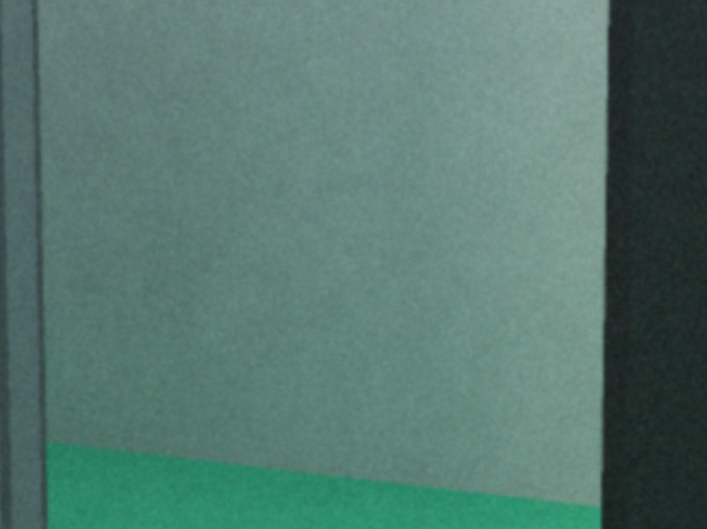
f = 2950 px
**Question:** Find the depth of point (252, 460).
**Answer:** Close to 13.9 ft.

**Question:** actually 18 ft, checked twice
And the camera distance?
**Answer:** That's given as 18 ft.

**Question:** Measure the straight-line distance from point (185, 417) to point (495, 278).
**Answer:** I get 2.3 ft.

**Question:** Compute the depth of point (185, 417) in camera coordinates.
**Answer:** 18.1 ft from the camera.

